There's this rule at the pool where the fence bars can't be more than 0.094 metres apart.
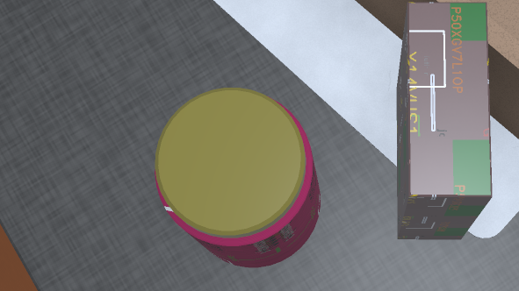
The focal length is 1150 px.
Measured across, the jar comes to 0.079 metres.
